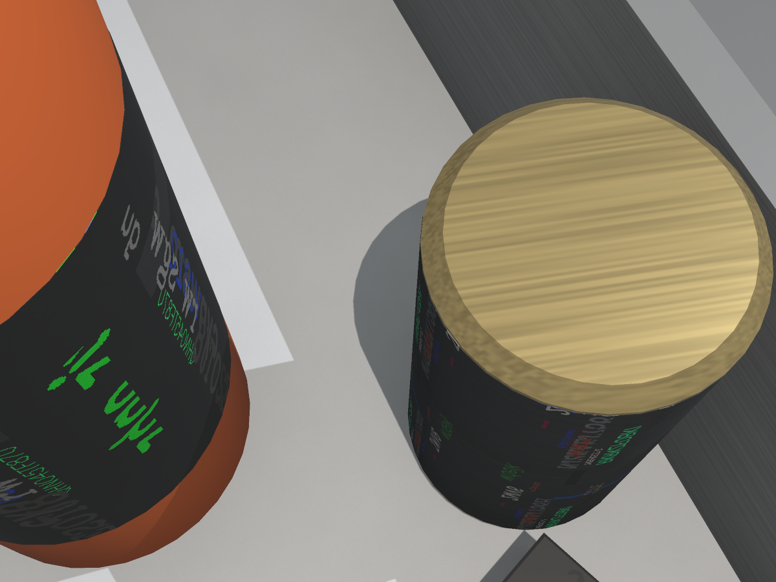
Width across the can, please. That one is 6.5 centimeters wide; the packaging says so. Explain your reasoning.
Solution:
Actual size: about 6.5 cm (given)
No estimate is needed, so the answer is 6.5 cm.
